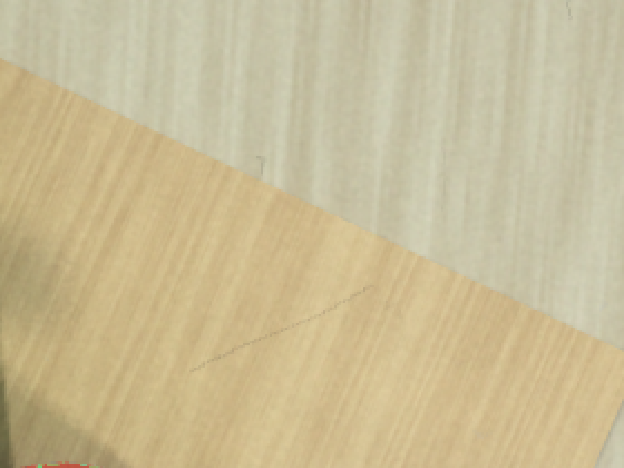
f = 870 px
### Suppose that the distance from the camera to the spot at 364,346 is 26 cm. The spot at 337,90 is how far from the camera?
The depth is 26.5 cm.

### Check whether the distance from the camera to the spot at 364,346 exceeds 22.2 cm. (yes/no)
Yes.

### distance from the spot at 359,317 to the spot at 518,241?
It comes to 5.6 cm.

